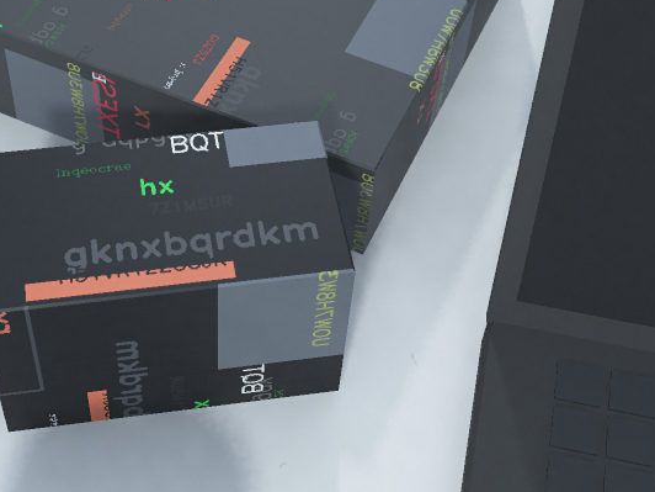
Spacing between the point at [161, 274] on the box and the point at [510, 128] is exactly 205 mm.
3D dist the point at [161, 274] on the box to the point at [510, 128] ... 205 mm
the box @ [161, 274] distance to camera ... 411 mm
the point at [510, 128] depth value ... 560 mm
